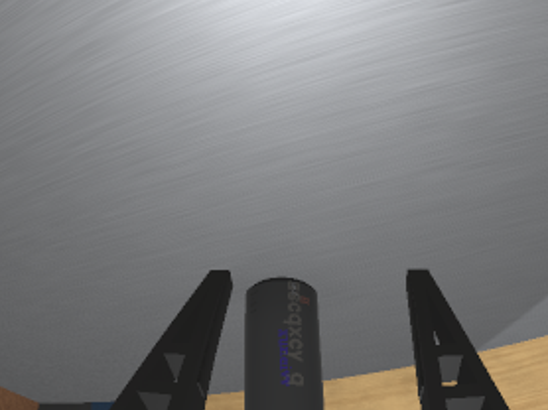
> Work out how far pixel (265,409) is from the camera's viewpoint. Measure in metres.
0.28m
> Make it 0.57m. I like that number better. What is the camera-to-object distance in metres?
0.28m
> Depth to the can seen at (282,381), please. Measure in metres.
0.29m
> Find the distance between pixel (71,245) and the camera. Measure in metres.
0.31m
